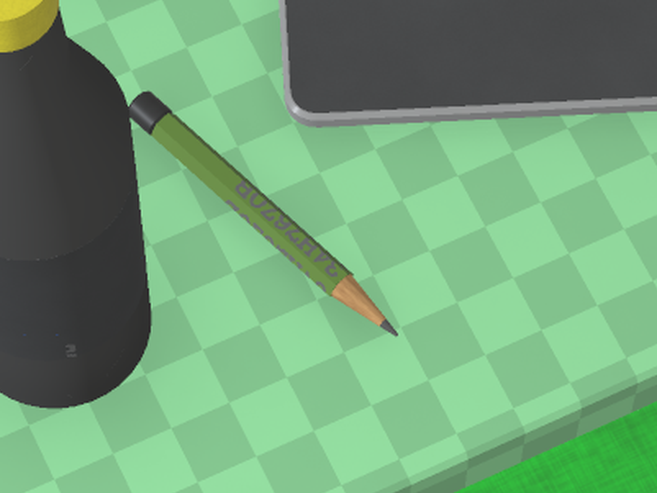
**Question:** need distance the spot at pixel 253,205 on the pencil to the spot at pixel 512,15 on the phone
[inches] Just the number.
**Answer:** 4.3

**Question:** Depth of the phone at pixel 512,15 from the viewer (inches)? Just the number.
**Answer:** 44.1

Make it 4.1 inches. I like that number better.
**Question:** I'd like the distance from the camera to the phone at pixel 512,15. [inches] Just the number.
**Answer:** 44.1

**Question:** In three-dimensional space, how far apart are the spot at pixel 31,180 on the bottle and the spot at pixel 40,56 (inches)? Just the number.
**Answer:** 2

